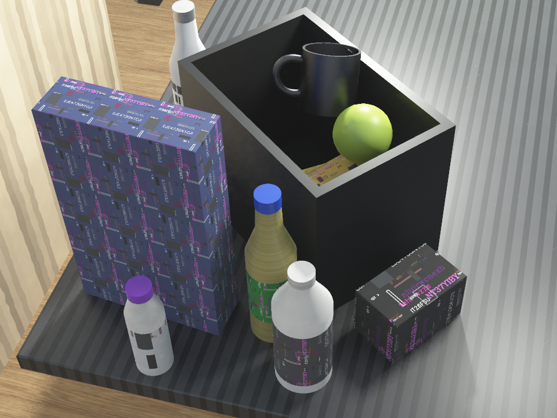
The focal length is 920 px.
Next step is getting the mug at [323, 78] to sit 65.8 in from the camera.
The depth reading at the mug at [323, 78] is 44.4 in.
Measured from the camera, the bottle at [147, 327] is 40.7 in away.
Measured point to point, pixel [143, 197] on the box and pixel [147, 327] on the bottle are 5.9 in apart.
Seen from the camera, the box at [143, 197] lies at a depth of 39.4 in.
